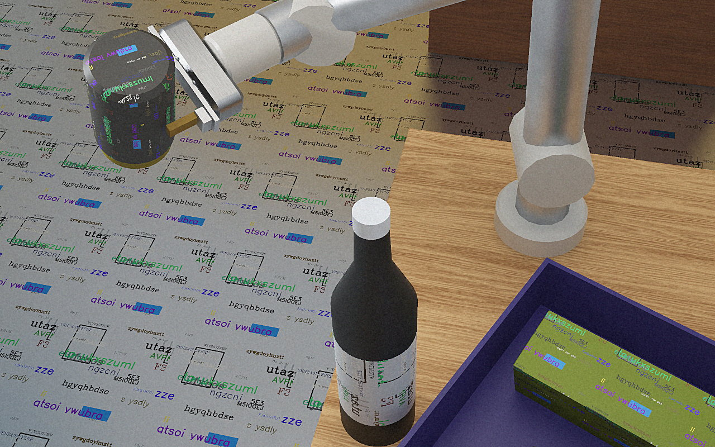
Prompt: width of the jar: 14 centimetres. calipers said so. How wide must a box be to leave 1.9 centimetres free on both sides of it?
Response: 17.8 centimetres

